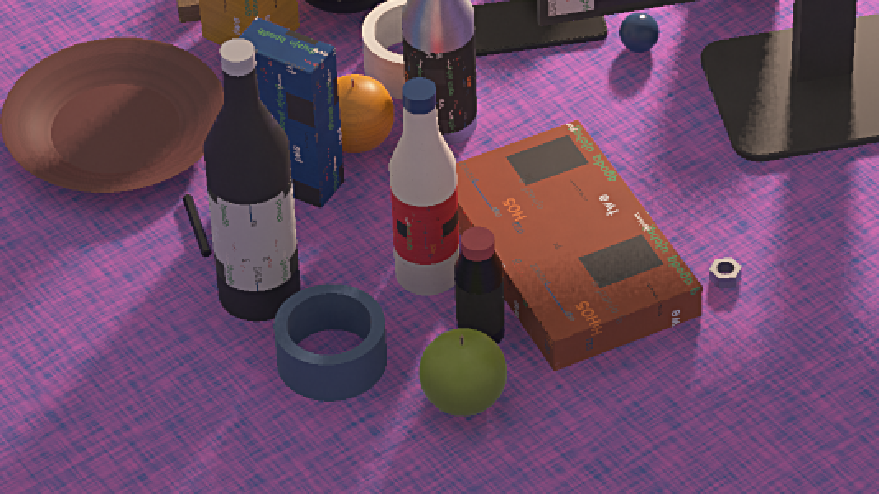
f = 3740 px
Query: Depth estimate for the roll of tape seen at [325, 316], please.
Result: Its depth is about 3.39 meters.
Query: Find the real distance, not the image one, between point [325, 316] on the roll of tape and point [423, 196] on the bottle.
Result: About 0.15 meters.
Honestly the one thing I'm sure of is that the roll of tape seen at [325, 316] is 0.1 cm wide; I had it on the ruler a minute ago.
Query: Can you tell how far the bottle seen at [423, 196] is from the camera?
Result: Somewhere near 3.35 meters.
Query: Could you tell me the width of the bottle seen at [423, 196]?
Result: Looks like 0.06 meters.
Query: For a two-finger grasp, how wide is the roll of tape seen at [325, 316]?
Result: It looks closer to 0.1 meters, so I'd double-check that 0.1 cm.
